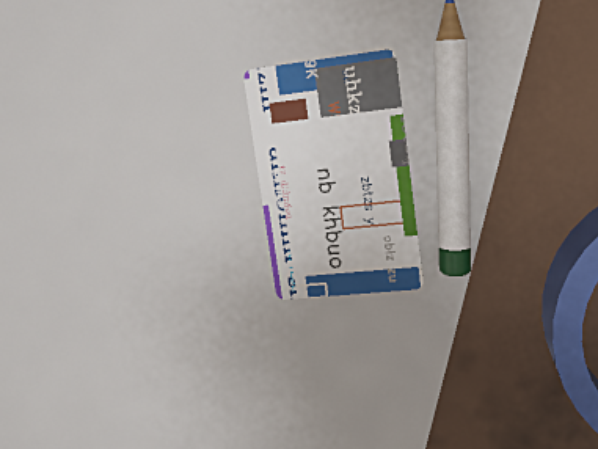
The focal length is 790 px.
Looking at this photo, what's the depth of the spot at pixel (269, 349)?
0.3m

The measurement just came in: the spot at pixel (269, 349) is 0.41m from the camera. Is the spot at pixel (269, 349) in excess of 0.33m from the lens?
yes

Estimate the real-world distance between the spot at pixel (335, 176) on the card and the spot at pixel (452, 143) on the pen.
0.06m

